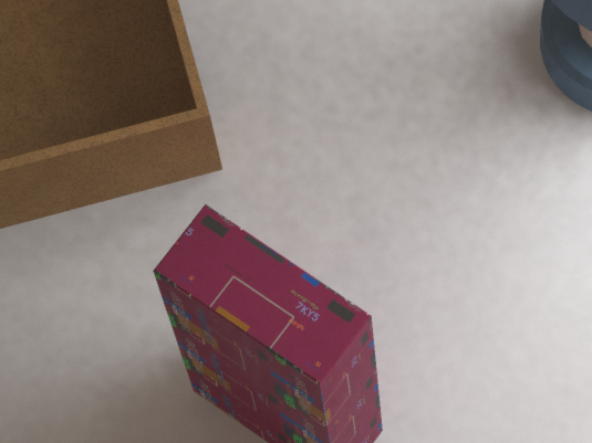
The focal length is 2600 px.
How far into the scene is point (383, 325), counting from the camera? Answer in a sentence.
The depth is 1340 mm.
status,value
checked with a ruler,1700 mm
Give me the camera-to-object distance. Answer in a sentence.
It's 1700 mm away.
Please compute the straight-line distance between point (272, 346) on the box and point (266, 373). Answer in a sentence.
It comes to 61 mm.
